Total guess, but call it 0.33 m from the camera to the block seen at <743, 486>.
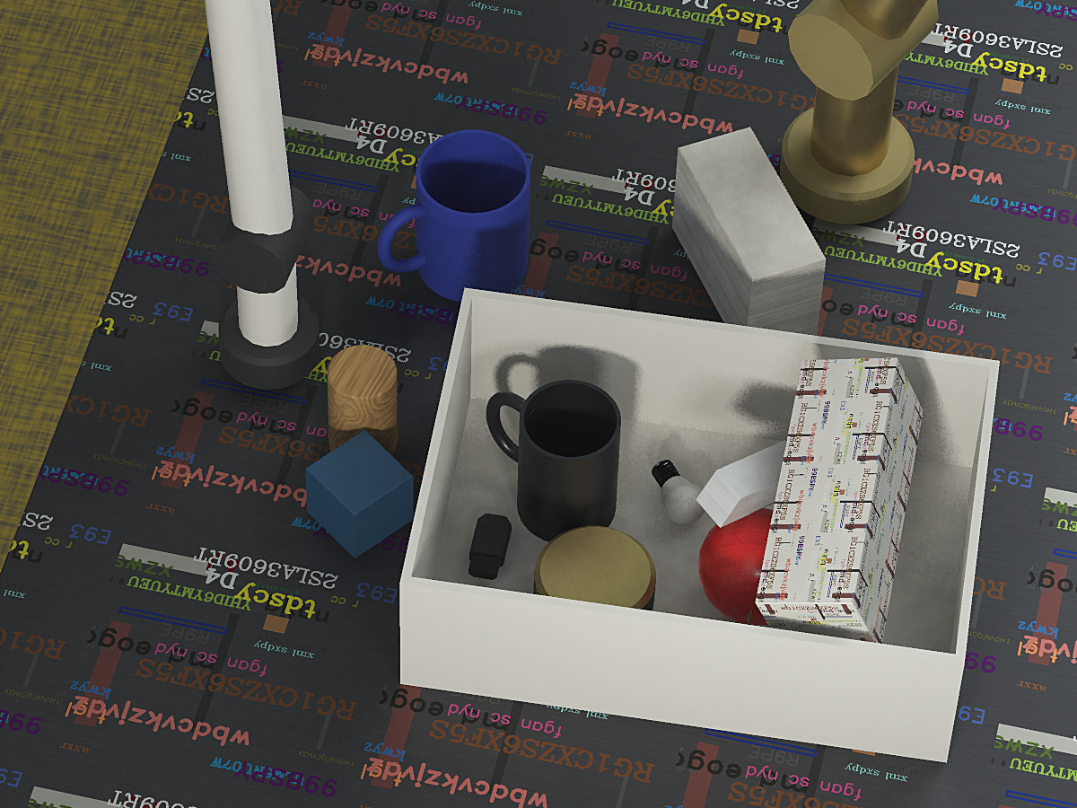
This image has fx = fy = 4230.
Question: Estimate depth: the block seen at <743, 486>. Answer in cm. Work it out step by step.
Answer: Real size ≈ 6.0 cm
Edge pixels: (702, 506), (780, 470)
Size in the image = √((780 − 702)² + (506 − 470)²) = 86 px
Depth = focal length × real size ÷ size in the image = 4230 × 6.0 ÷ 86 = 295.1 cm
